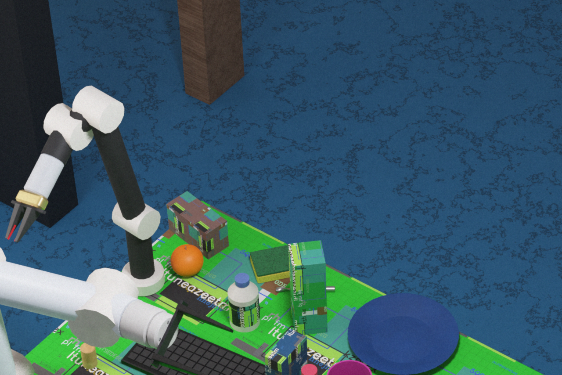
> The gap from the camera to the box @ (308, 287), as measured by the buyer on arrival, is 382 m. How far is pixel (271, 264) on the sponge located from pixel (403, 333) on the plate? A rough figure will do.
33 centimetres
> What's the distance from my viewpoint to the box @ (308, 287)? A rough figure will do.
That 382 m doesn't fit this picture. I'd estimate 382 centimetres.
